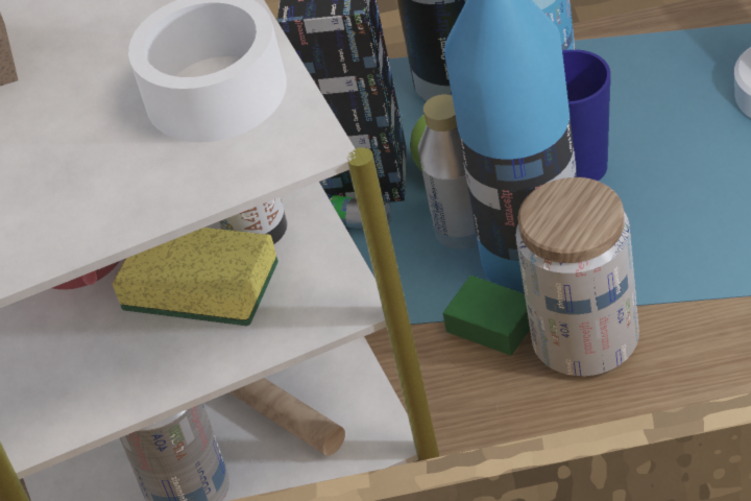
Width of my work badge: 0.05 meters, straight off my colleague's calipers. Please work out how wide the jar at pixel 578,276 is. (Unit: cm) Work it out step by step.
Depth ≈ 144.9 cm
Opposite edges: (522, 282), (633, 271)
Apparent size = √((633 - 522)² + (282 - 271)²) = 112 px
Focal length ≈ 1910 px
True size = depth · apparent size / focal length = 144.9 · 112 / 1910 = 8.5 cm
